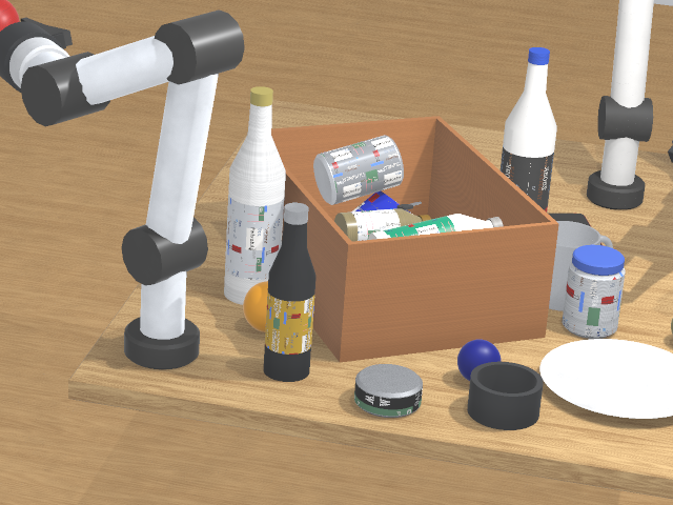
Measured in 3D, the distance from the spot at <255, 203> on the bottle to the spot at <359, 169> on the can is 0.18 metres.
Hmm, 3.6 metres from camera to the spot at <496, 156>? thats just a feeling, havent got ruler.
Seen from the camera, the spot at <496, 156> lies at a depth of 3.33 metres.
